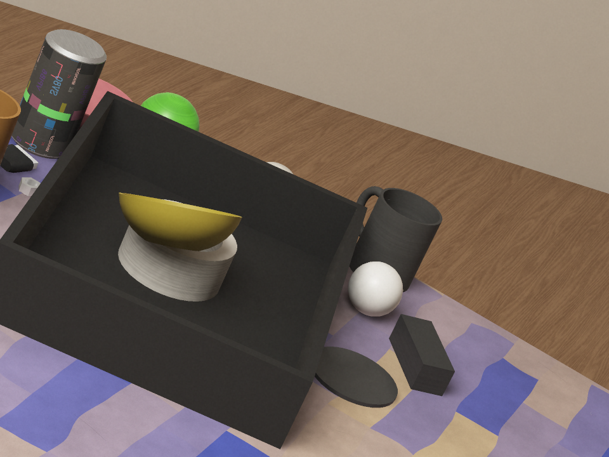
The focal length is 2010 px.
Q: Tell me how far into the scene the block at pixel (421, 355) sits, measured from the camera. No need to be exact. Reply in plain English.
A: The depth is 2 m.
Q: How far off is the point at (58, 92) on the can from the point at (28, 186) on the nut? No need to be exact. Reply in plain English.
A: Looks like 0.1 m.
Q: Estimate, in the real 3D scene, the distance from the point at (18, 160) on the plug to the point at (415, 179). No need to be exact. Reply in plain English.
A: Estimated: 2.8 m.
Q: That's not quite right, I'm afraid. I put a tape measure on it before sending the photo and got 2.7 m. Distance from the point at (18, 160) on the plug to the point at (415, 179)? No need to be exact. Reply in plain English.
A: That's given as 2.7 m.
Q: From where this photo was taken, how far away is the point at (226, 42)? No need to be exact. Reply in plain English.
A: The camera is 4.7 m from the point at (226, 42).
